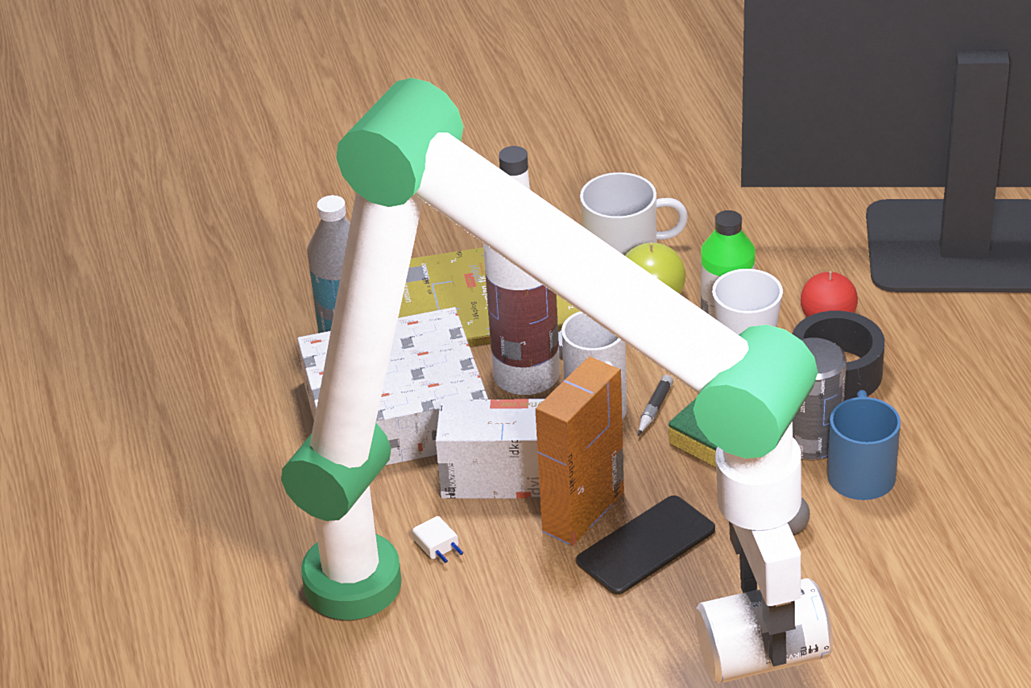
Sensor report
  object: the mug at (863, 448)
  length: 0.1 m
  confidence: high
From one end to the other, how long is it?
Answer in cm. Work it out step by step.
Physical size ≈ 10.0 cm, as given
No estimate is needed, so the answer is 10.0 cm.
